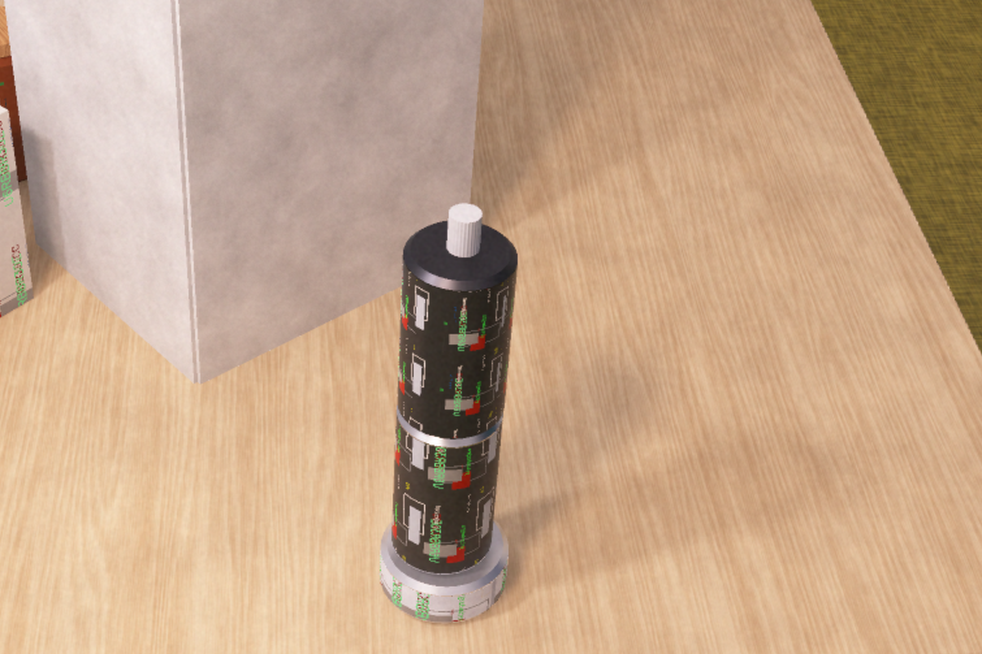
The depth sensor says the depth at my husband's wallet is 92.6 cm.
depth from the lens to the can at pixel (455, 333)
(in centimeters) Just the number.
96.1
